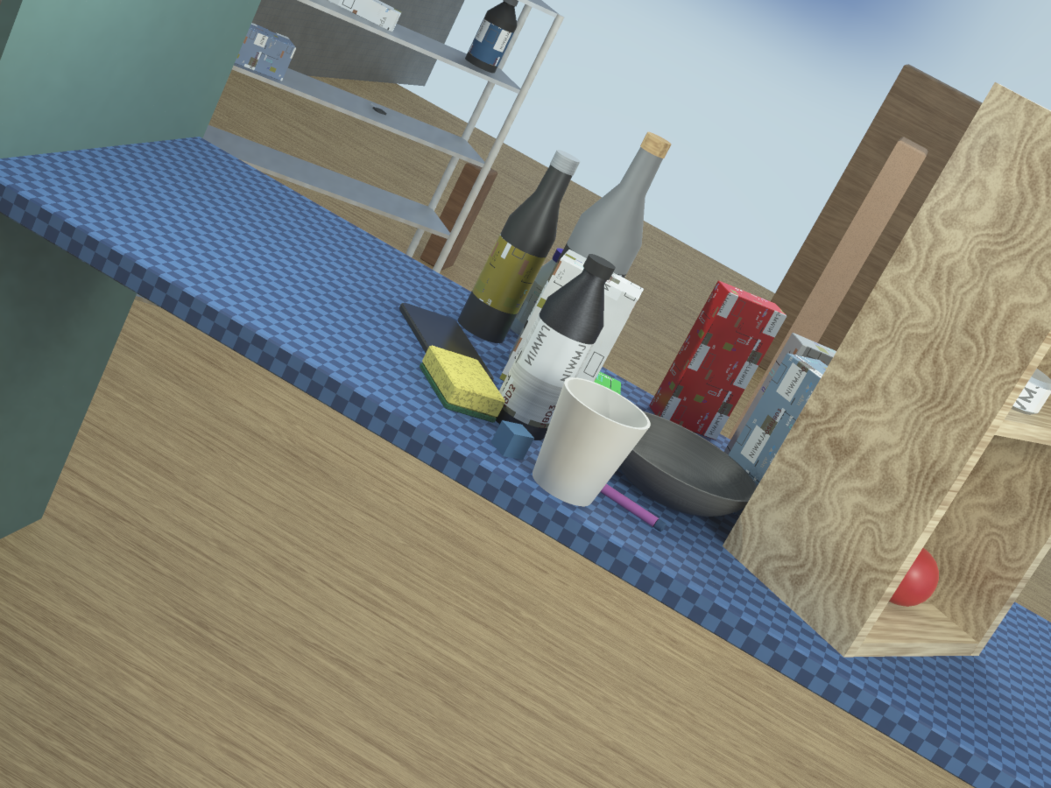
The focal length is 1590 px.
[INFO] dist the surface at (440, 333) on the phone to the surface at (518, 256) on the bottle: 0.13 m
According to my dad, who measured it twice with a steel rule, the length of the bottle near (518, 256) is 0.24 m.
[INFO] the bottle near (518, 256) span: 0.24 m
